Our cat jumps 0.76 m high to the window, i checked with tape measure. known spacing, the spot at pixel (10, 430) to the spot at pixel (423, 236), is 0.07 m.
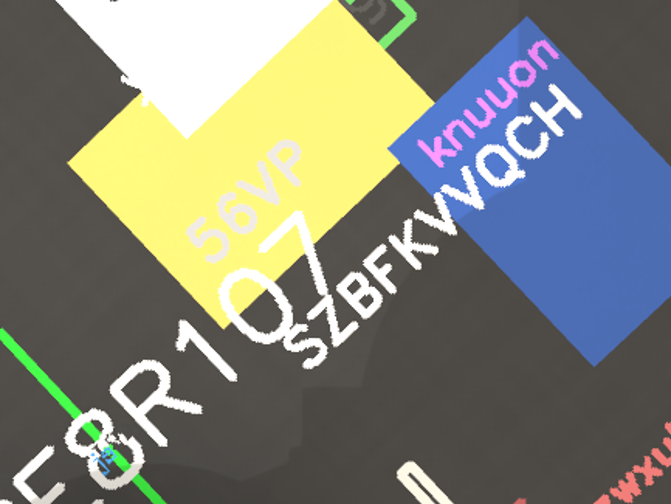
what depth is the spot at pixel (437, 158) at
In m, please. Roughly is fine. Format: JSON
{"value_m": 0.13}
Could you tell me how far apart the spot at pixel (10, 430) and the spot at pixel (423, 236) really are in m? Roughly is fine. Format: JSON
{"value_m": 0.07}
